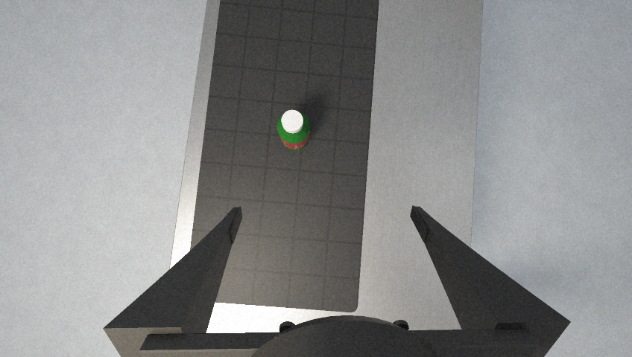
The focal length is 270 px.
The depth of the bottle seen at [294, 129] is 0.377 metres.
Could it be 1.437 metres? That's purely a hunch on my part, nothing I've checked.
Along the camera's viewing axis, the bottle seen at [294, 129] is 0.377 metres out.
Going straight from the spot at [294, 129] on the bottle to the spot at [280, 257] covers 0.219 metres.
